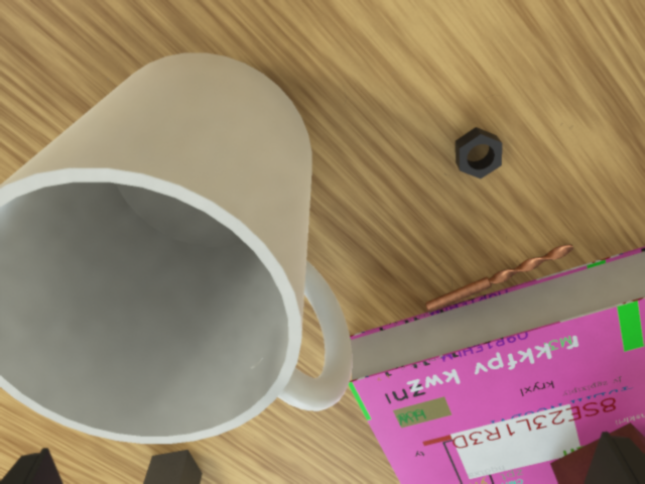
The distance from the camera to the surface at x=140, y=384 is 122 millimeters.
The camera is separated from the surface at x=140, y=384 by 122 millimeters.
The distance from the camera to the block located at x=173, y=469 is 221 millimeters.
